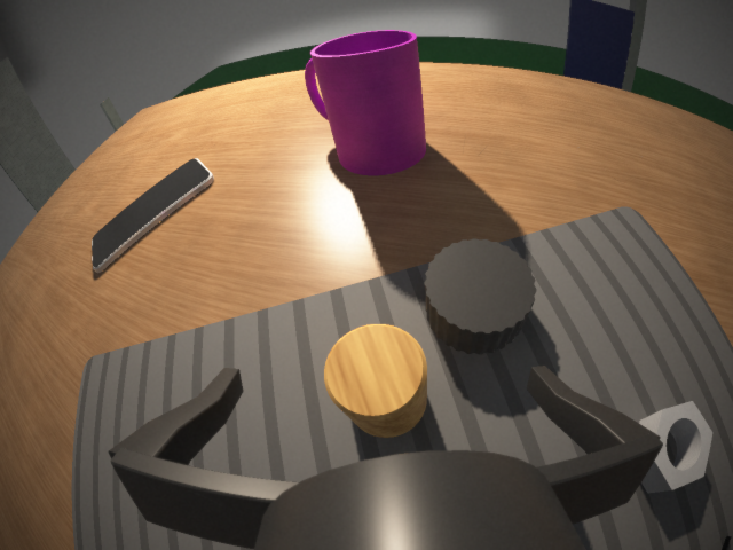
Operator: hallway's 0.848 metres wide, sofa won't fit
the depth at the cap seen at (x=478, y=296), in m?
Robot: 0.145 metres
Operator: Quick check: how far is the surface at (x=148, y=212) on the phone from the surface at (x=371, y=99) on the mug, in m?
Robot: 0.245 metres
